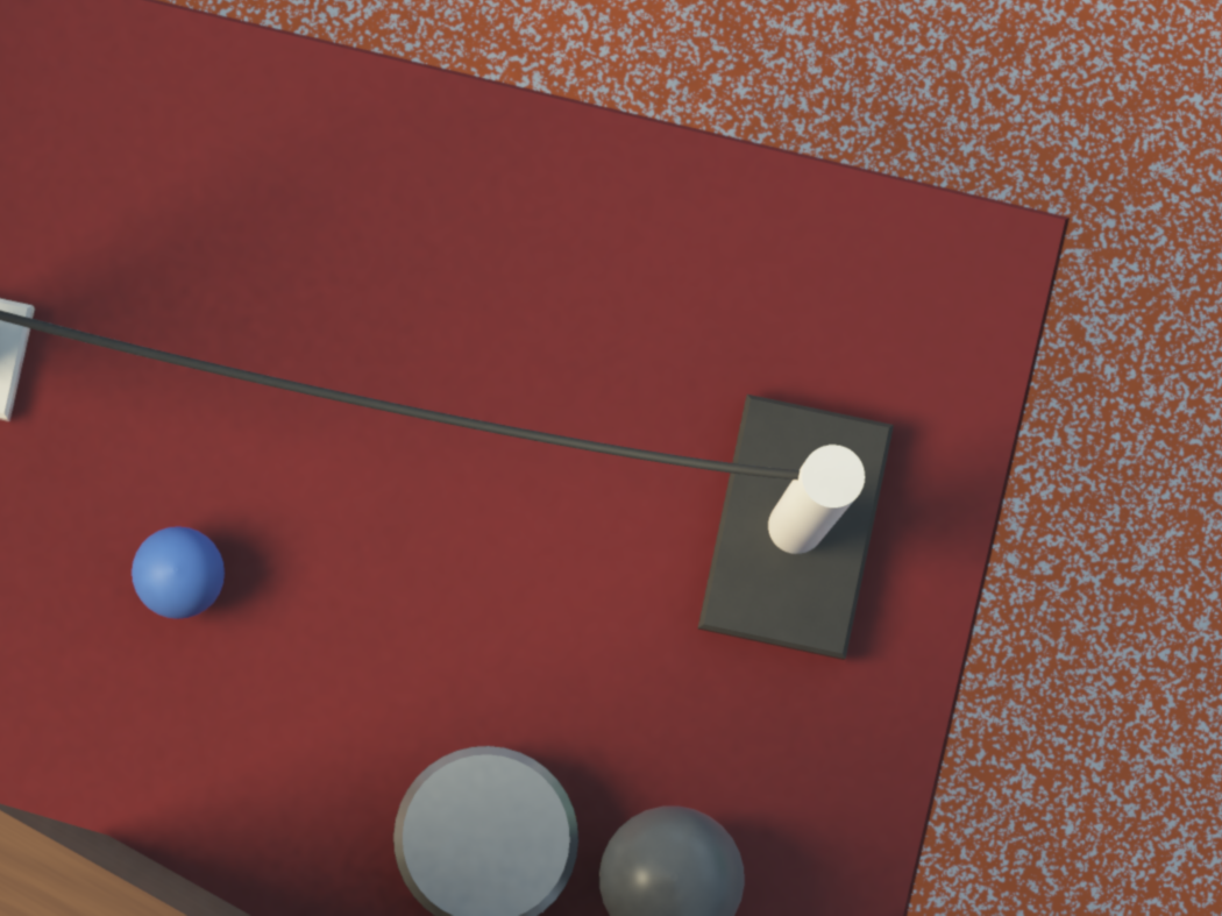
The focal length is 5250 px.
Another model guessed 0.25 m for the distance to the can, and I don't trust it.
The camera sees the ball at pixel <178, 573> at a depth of 2.42 m.
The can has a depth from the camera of 2.42 m.
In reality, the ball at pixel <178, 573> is 0.04 m wide.
